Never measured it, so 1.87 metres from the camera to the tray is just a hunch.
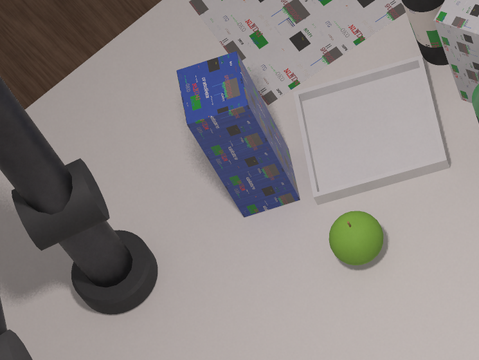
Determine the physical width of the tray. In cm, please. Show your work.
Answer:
Distance from the camera ~ 217.6 cm
Edges: (304, 148), (436, 111)
Apparent size = sqrt((436 - 304)**2 + (148 - 111)**2) = 137 px
Focal length ~ 1790 px
Physical size = distance from the camera * apparent size / focal length = 217.6 * 137 / 1790 = 16.7 cm
